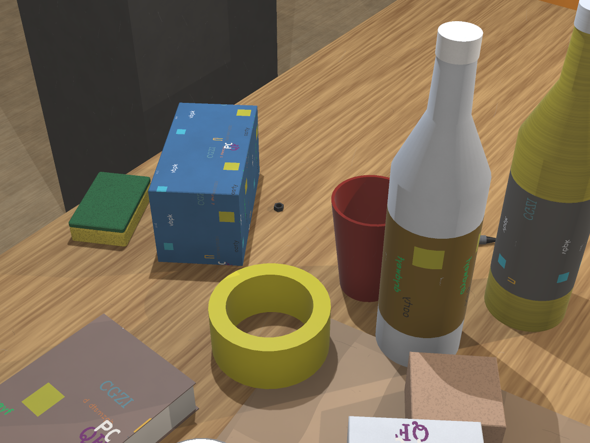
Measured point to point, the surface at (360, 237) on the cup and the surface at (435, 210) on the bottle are 12.5 cm apart.
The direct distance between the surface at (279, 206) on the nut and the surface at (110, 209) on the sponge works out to 17.9 cm.
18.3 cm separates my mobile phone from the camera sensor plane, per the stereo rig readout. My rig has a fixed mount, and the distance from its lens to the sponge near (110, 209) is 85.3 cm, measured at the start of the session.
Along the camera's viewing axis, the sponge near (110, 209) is 85.3 cm out.
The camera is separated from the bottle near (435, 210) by 60.3 cm.
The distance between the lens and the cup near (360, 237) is 72 cm.
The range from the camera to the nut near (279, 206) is 89.7 cm.
